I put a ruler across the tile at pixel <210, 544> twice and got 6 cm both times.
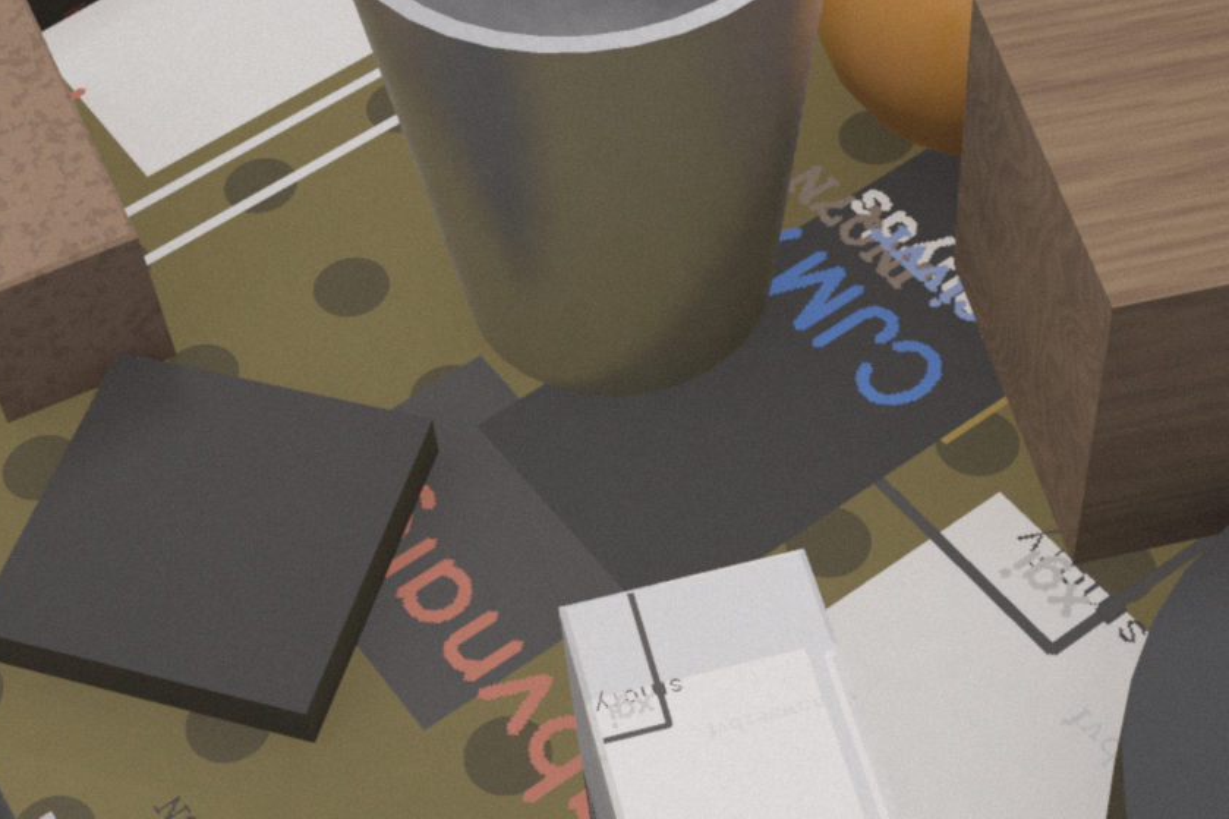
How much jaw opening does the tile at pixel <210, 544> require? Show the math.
Actual size = 6.0 cm (as stated)
No estimate is needed, so the answer is 6.0 cm.
